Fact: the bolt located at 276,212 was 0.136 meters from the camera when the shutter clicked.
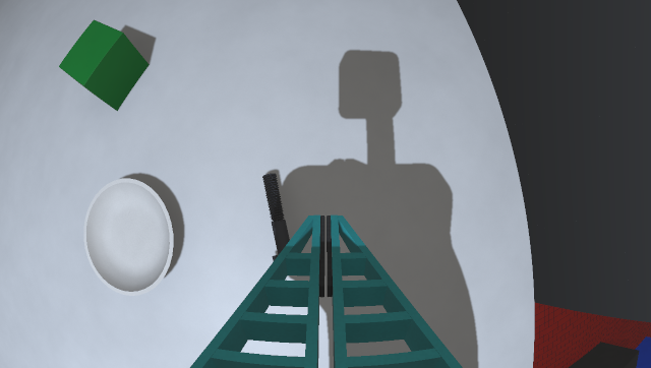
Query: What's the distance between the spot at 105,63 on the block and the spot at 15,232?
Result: roughly 0.156 meters
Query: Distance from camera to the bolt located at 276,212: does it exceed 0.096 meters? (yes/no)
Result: yes
